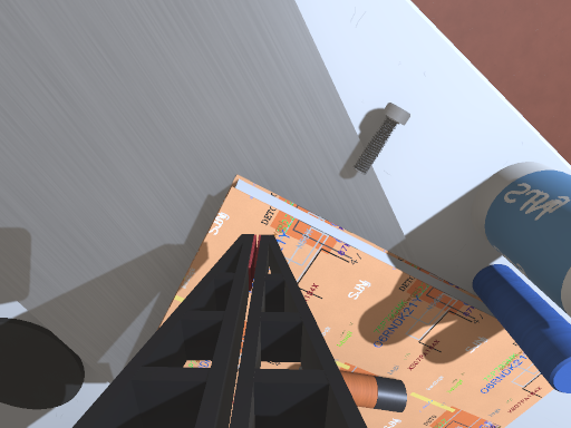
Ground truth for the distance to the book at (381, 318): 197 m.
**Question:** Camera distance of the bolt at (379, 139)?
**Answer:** about 164 millimetres

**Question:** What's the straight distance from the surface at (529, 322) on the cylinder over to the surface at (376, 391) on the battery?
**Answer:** about 91 millimetres

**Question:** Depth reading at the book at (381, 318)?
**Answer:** That 197 m doesn't fit this picture. I'd estimate 197 millimetres.

